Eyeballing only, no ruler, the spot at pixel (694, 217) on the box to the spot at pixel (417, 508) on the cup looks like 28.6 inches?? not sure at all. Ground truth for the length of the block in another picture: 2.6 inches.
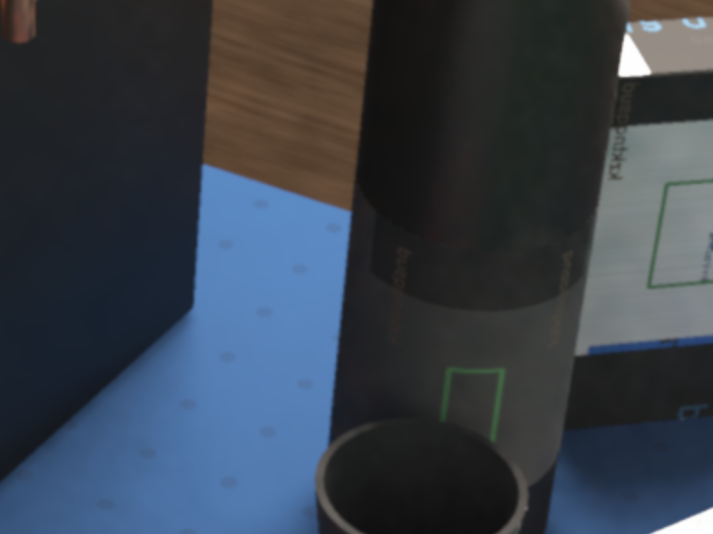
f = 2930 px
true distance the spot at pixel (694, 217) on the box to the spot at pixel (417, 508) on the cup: 6.7 inches.
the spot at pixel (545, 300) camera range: 40.8 inches.
